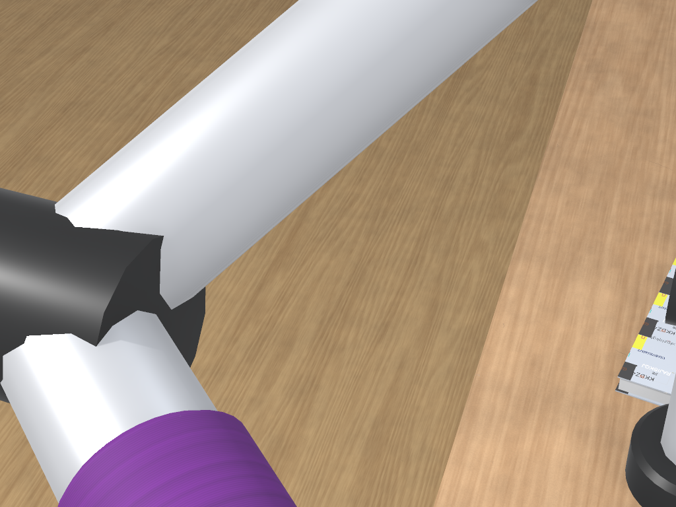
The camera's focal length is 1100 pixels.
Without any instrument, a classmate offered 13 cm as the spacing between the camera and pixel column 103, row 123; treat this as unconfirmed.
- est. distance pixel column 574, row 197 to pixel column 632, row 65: 25.2 cm
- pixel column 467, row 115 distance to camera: 262.3 cm
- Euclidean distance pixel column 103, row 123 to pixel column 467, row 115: 87.2 cm
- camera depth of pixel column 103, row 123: 264.1 cm
